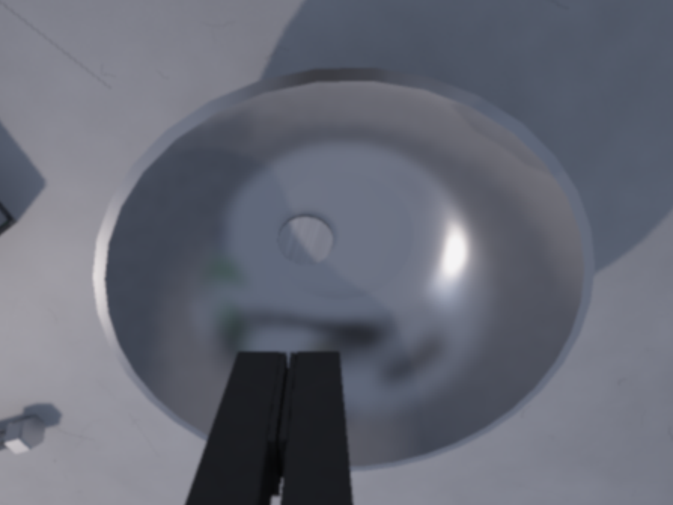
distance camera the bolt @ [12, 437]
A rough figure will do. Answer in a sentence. The z-distance from the camera to the bolt @ [12, 437] is 23 cm.
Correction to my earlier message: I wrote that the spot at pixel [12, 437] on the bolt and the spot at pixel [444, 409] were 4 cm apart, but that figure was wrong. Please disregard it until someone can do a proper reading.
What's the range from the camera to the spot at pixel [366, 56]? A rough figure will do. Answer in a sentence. The spot at pixel [366, 56] has a depth from the camera of 16 cm.
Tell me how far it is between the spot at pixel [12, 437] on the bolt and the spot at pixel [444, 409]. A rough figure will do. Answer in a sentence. A string stretched from the spot at pixel [12, 437] on the bolt to the spot at pixel [444, 409] would measure 22 cm.
